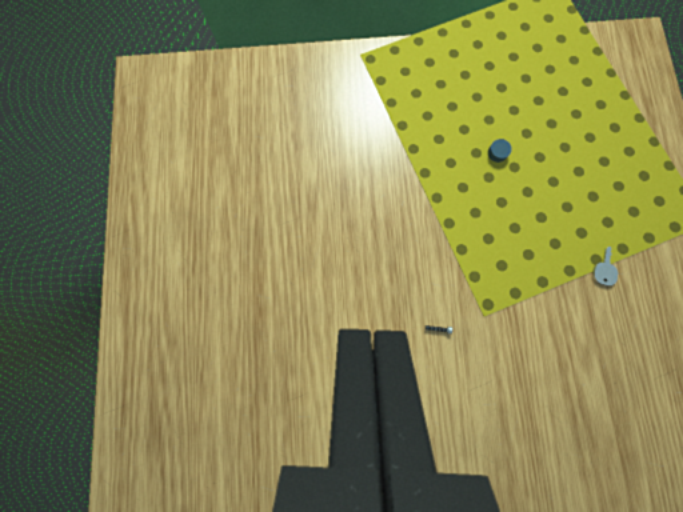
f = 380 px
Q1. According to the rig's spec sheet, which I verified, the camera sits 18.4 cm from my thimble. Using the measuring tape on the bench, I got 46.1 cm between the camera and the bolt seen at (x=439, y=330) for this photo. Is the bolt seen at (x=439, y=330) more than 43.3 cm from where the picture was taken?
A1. Yes

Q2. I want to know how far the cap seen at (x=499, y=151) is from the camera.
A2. 49.8 cm

